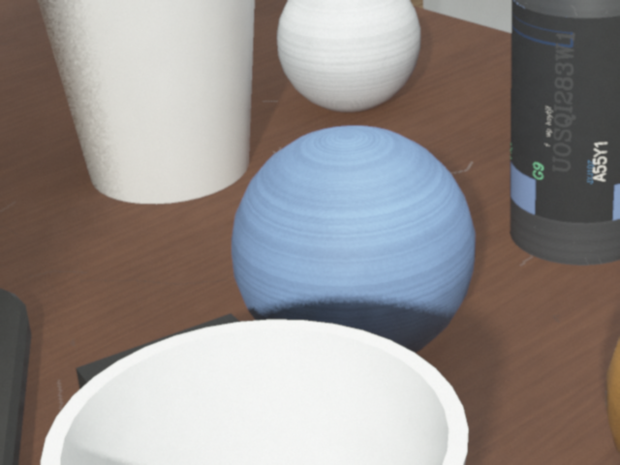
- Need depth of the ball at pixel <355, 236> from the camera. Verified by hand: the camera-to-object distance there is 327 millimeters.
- 327 millimeters
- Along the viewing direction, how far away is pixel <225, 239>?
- about 439 millimeters
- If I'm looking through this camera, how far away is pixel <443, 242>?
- about 335 millimeters
